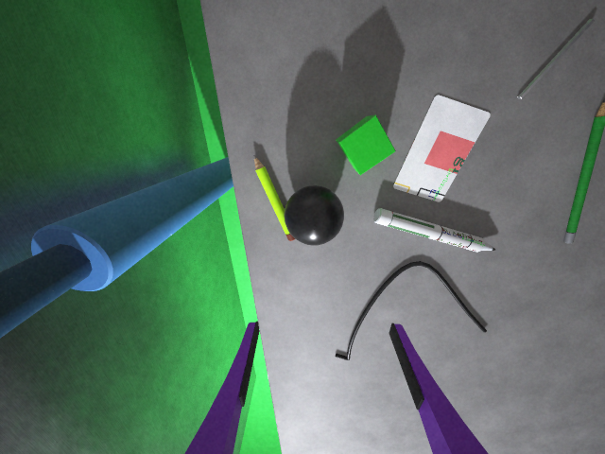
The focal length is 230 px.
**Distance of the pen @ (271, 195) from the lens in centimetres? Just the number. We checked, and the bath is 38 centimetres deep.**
22.7

